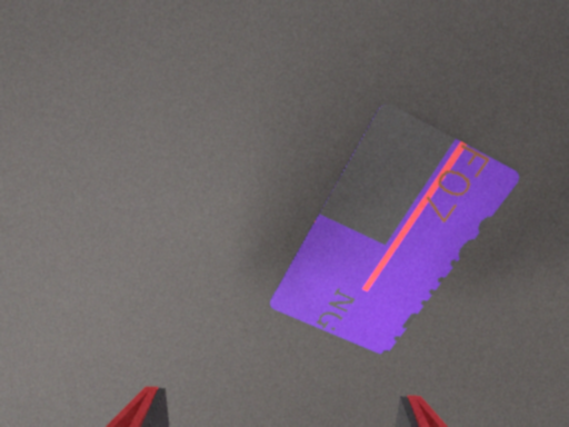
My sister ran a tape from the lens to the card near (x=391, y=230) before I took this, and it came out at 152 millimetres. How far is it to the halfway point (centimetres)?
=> 7.6 cm
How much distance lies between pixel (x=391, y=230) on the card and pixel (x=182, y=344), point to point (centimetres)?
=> 11.9 cm
